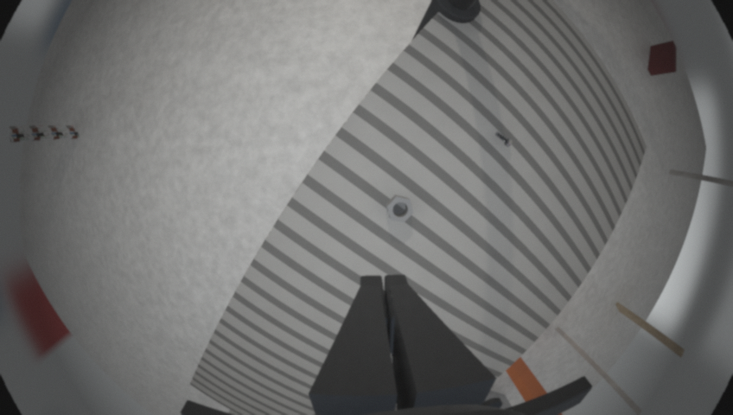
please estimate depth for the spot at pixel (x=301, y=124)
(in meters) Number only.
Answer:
1.161
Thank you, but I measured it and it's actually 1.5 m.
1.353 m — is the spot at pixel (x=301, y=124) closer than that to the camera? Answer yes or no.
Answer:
no
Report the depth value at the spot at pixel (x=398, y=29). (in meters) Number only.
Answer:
1.388
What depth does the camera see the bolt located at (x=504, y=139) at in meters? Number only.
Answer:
0.501
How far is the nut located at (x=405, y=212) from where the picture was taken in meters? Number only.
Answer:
0.525
